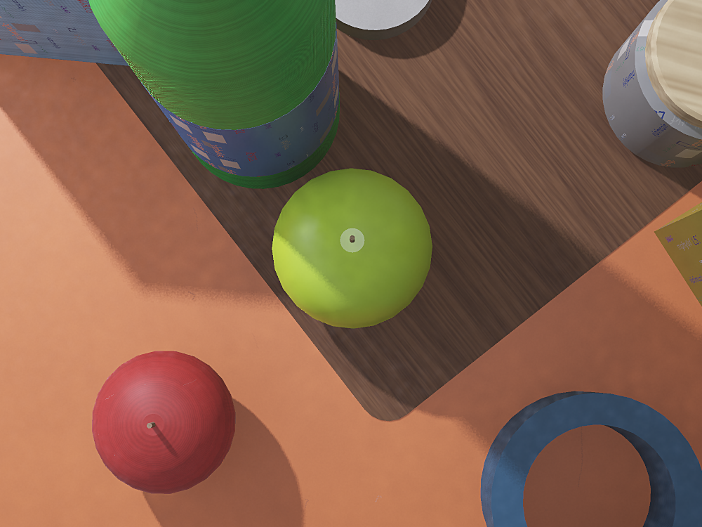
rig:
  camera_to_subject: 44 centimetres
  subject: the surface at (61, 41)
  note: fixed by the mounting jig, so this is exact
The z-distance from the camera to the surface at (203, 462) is 42 centimetres.
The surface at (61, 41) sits 44 centimetres from the camera.
